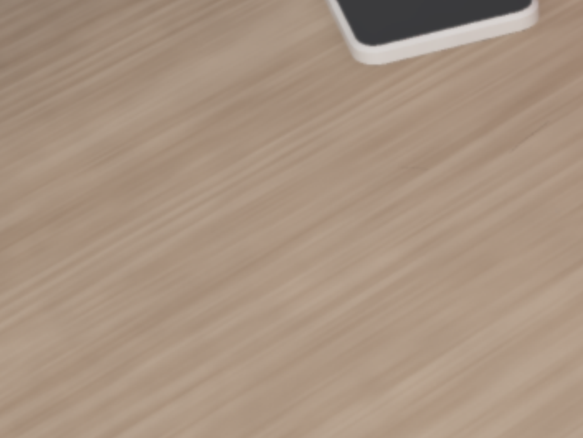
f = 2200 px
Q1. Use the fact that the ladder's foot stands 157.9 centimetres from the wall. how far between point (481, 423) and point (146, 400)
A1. approx 10 centimetres

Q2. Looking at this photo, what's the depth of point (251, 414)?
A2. It's about 64 centimetres away.

